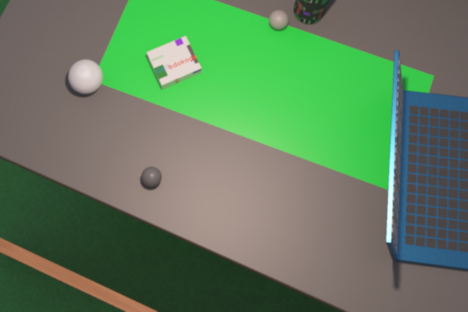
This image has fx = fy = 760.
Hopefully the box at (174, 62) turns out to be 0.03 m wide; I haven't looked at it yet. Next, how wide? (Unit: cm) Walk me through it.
Depth ≈ 147.9 cm
Opposite edges: (154, 71), (194, 53)
Apparent size = √((194 − 154)² + (71 − 53)²) = 44 px
Actual size = depth × apparent size / focal length = 147.9 × 44 / 760 = 8.6 cm
